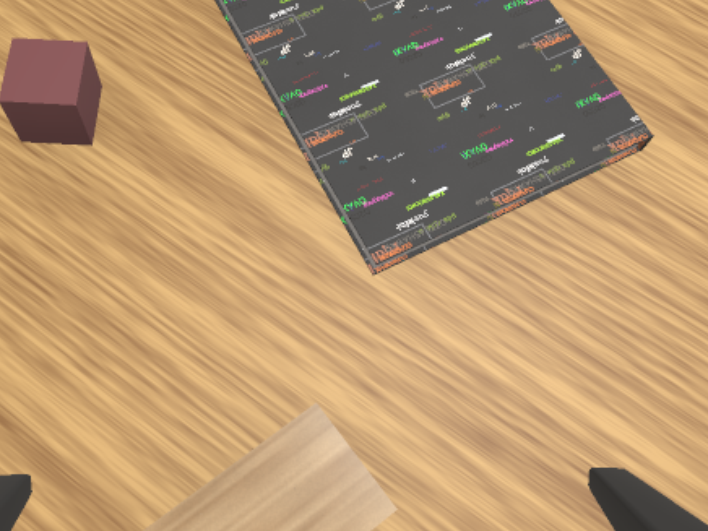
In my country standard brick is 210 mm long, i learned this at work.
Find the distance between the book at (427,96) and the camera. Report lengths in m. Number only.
0.328

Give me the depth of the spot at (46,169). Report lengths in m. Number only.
0.313

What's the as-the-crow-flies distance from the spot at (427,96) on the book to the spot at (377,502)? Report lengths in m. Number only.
0.169

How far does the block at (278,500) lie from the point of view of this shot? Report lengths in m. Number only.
0.235

